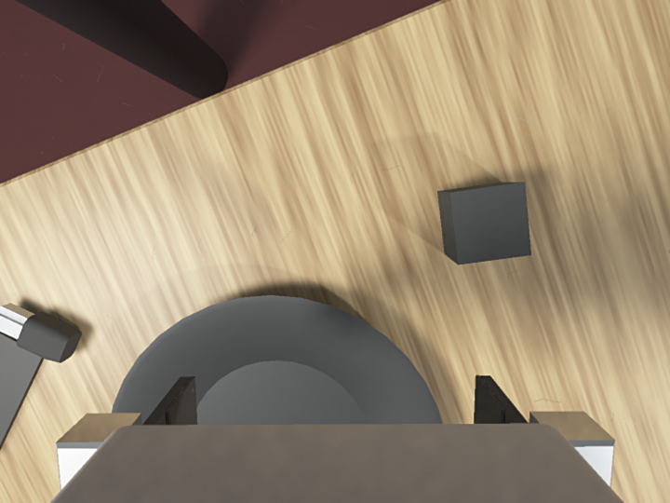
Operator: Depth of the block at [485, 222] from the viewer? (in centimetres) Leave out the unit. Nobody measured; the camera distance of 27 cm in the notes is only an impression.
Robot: 19.3
